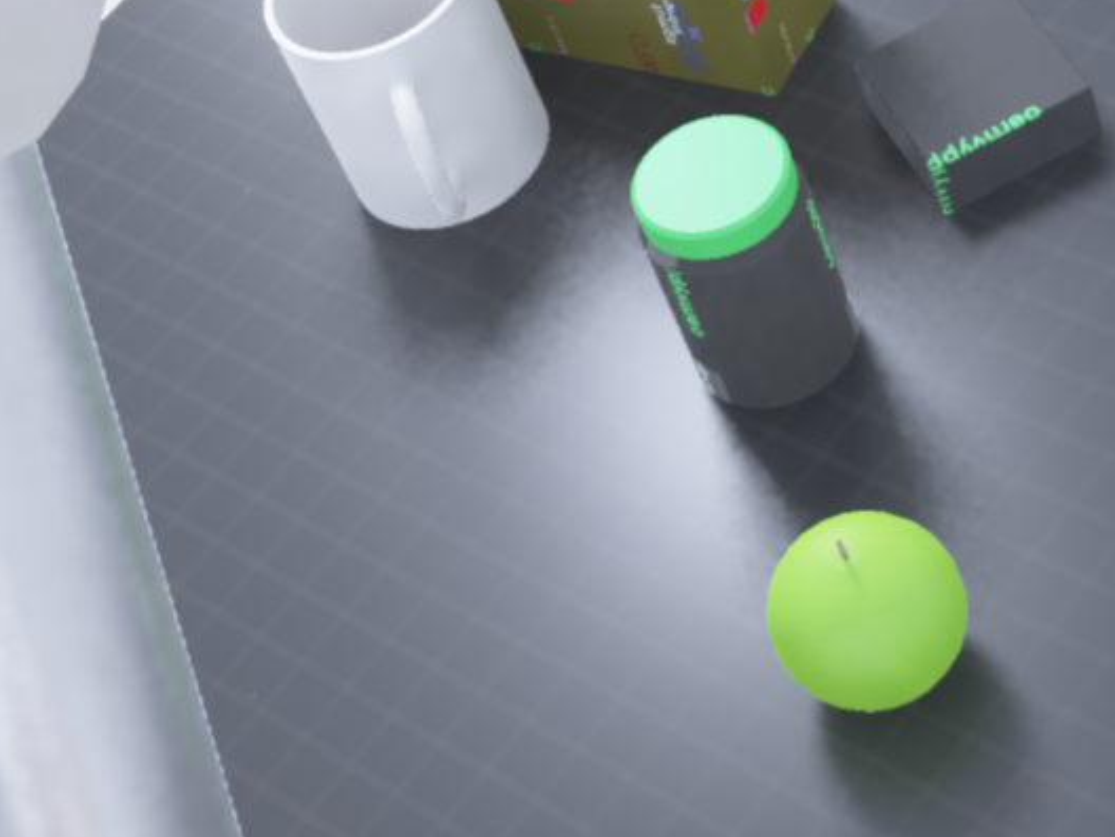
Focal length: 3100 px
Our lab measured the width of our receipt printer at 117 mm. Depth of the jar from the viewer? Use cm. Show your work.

Physical size ~ 6.5 cm
Edge pixels: (664, 292), (824, 232)
Size in pixels = sqrt((824 - 664)**2 + (292 - 232)**2) = 171 px
Distance = focal length * physical size / size in pixels = 3100 * 6.5 / 171 = 117.8 cm
